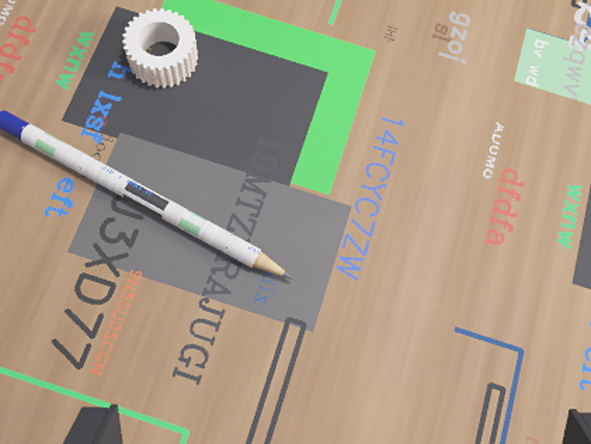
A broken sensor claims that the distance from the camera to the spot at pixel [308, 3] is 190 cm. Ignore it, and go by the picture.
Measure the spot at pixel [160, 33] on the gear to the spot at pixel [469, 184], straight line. 13.7 cm
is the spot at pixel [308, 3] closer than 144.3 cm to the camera Yes
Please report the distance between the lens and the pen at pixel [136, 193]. 23 cm
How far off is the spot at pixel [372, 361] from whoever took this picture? 22.2 cm
